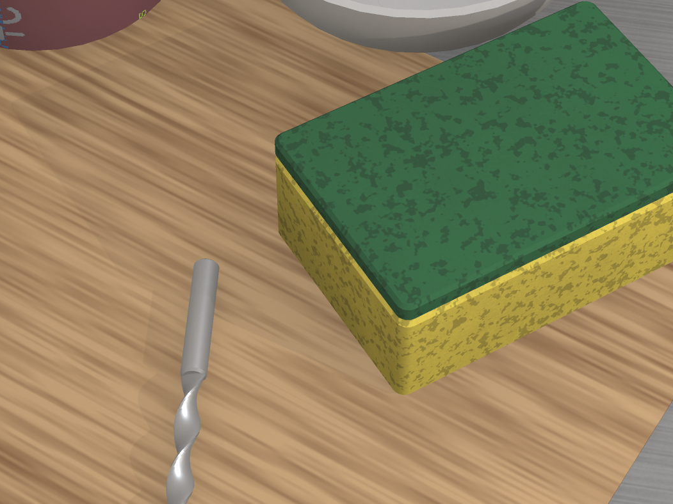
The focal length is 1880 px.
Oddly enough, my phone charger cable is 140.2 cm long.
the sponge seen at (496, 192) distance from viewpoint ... 46.5 cm
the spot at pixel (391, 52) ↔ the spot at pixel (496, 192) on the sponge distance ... 9.7 cm
